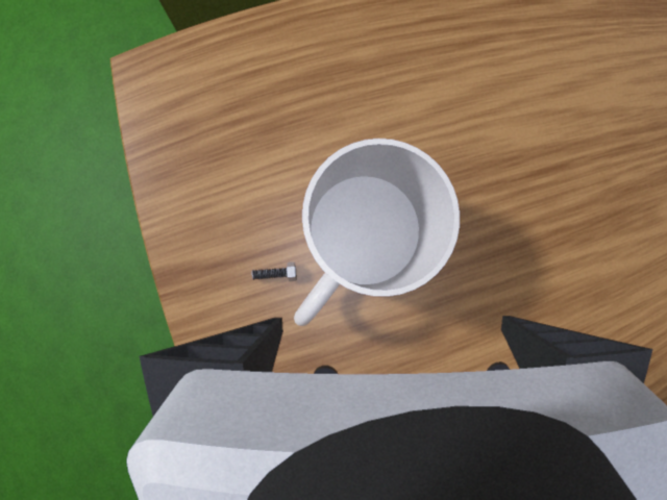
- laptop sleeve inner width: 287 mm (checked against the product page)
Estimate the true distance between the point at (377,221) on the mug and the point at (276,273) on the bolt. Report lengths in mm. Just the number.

85

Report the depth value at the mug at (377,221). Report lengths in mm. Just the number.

326

